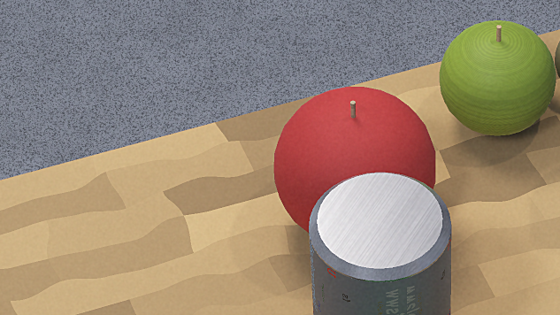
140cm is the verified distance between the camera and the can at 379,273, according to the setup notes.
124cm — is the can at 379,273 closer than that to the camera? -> No
